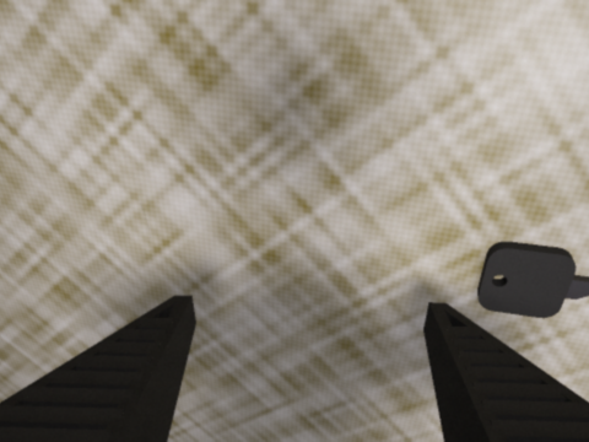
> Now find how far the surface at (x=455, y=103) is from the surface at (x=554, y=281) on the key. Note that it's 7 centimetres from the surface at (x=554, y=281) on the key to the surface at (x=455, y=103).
7 centimetres
